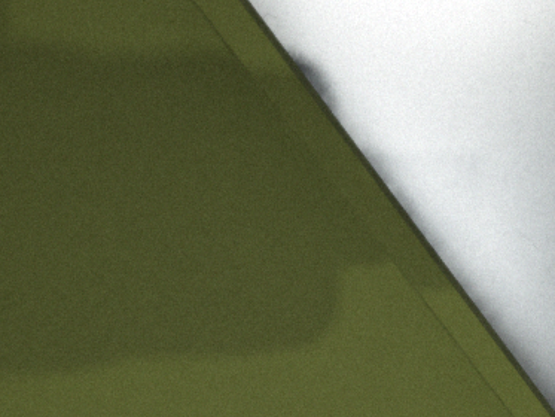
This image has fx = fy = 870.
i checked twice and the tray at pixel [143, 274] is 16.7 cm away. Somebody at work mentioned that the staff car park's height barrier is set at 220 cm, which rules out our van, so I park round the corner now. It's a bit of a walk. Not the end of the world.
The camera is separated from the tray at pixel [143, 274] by 16.7 cm.
